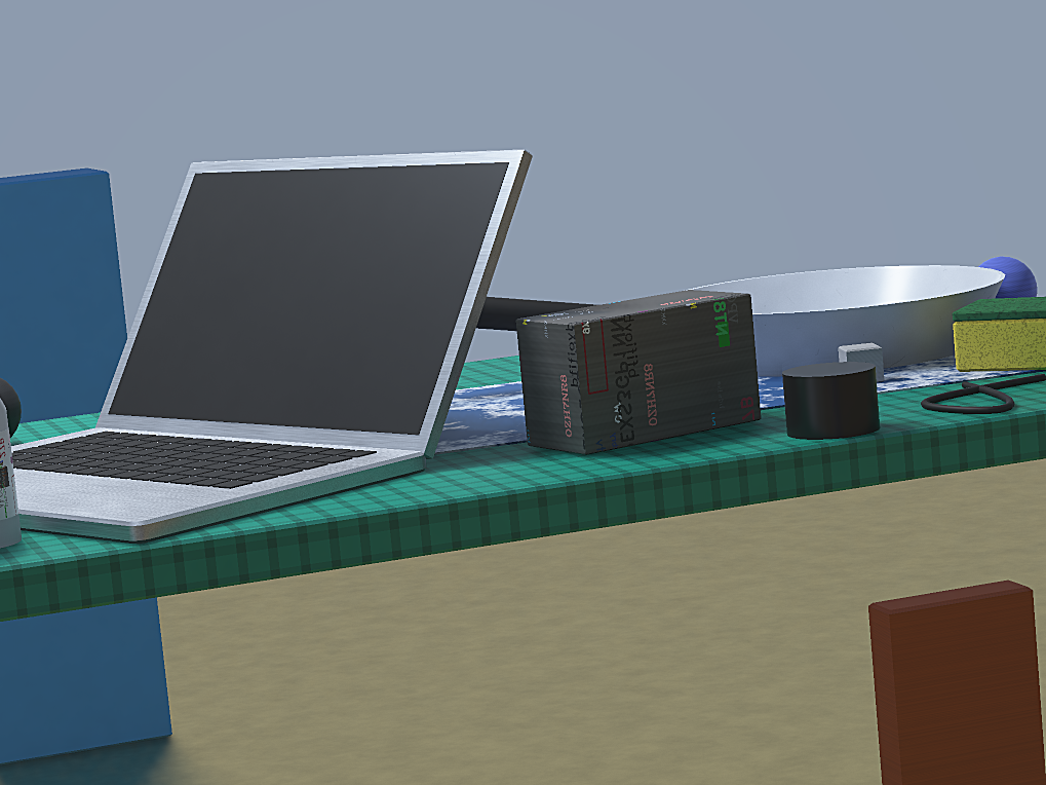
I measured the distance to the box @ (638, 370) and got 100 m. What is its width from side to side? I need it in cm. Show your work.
100 m can't be right, so I'll go by the picture.
Depth ≈ 165.9 cm
Opposite edges: (627, 300), (651, 440)
Size in pixels = √((651 − 627)² + (440 − 300)²) = 142 px
Focal length ≈ 2820 px
True size = depth × size in pixels ÷ focal length = 165.9 × 142 ÷ 2820 = 8.4 cm
